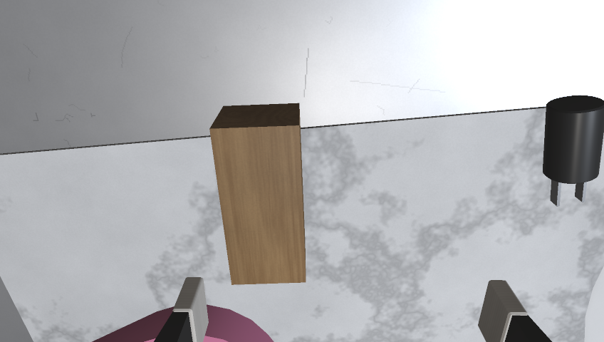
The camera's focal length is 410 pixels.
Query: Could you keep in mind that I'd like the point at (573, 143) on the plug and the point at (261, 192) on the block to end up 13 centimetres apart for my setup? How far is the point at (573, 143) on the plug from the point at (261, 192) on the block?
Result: 14.7 centimetres
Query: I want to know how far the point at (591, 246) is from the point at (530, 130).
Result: 9 centimetres
